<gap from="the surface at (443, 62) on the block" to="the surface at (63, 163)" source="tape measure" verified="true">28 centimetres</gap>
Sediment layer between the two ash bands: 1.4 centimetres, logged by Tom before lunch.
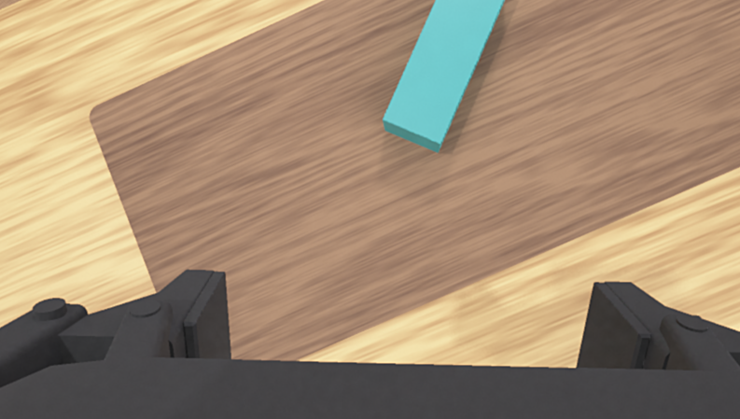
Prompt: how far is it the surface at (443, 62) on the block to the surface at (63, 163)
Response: I get 28 centimetres.

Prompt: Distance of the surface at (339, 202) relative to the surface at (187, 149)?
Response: 11.5 centimetres

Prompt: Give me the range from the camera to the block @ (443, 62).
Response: 31.6 centimetres from the camera.

